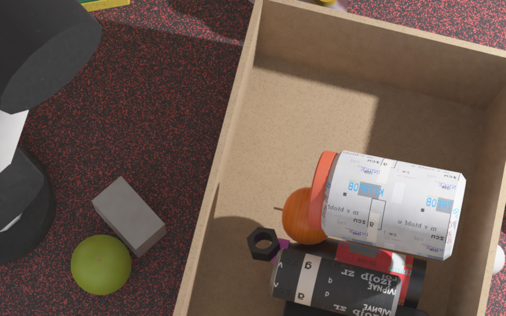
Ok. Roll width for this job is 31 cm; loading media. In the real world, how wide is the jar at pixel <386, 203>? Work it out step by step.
Depth ≈ 110.5 cm
Edge pixels: (376, 245), (393, 160)
Apparent span = √((393 - 376)² + (245 - 160)²) = 87 px
Focal length ≈ 1100 px
Physical span = depth · apparent span / focal length = 110.5 · 87 / 1100 = 8.7 cm
